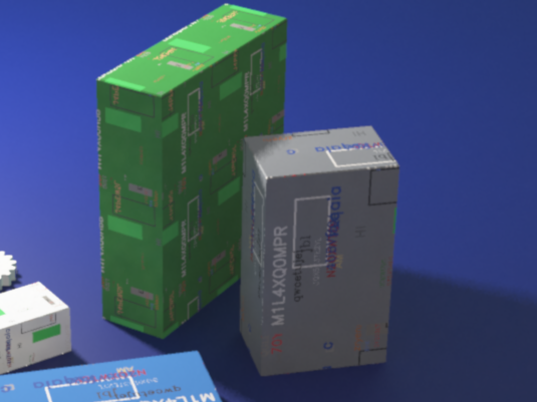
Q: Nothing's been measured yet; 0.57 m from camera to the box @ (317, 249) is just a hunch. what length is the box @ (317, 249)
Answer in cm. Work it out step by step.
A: Distance from the camera ≈ 130.2 cm
Edge pixels: (316, 369), (321, 131)
Size in the image = √((321 − 316)² + (369 − 131)²) = 238 px
Focal length ≈ 1830 px
Actual size = distance from the camera × size in the image / focal length = 130.2 × 238 / 1830 = 16.9 cm
